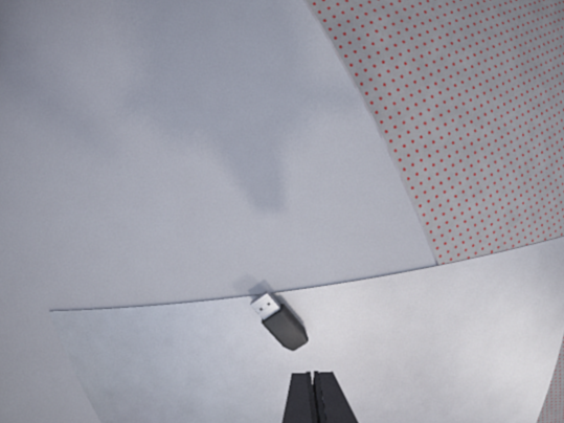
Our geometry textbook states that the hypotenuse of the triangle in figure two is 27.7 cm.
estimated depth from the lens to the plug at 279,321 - 17.8 cm
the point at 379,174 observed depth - 17.4 cm
